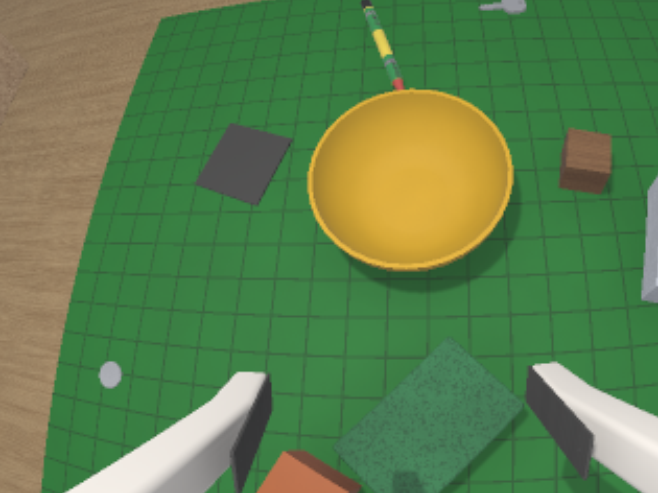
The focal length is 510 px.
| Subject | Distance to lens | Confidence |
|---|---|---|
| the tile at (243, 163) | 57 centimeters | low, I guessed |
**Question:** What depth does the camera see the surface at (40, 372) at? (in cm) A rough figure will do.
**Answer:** 123 centimeters

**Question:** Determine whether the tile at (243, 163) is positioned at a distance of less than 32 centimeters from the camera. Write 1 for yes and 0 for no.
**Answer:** 0

